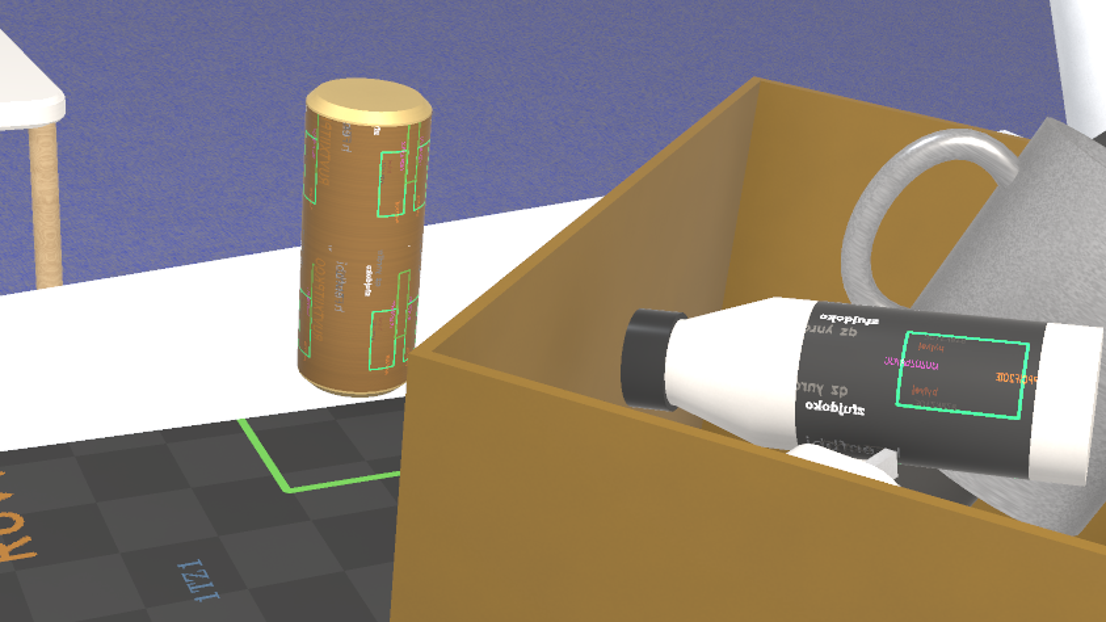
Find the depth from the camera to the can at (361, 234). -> 67.7 centimeters
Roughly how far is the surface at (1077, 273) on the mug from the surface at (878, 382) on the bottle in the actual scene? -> 8.6 centimeters
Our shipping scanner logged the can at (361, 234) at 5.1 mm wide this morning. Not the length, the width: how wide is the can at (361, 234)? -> 5.1 mm can't be right. It looks like about 5.1 centimeters.
